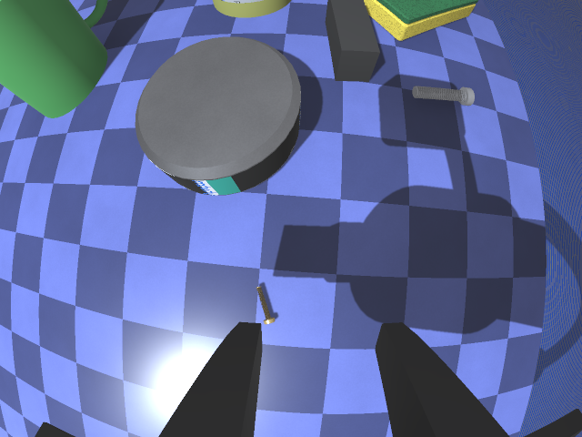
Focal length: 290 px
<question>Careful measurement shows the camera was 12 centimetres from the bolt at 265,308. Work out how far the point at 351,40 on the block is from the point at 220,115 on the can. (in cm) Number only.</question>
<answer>7.5</answer>
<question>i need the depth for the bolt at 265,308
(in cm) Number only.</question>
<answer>12</answer>
